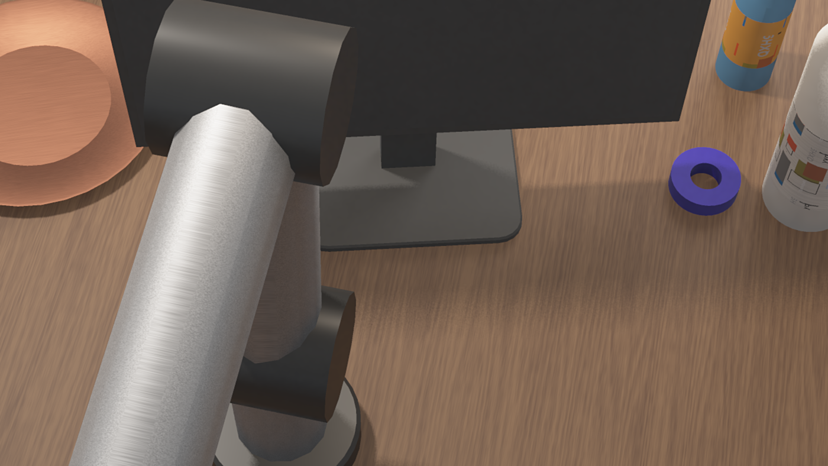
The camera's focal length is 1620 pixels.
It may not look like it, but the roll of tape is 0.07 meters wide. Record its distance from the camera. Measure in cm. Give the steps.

Physical span ≈ 7.0 cm (your figure)
Opposite edges: (670, 172), (738, 189)
Span in the image = sqrt((738 - 670)^2 + (189 - 172)^2) = 70 px
Distance from the camera = focal length * physical span / span in the image = 1620 * 7.0 / 70 = 162.0 cm
